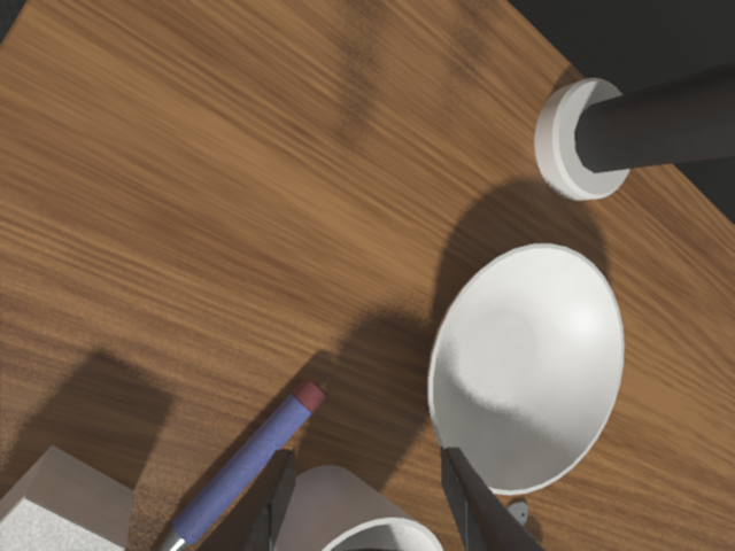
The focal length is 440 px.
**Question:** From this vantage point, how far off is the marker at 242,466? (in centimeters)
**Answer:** 25.1 cm

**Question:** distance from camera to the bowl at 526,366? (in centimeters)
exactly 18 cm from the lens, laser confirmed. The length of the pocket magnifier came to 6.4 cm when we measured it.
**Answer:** 18 cm

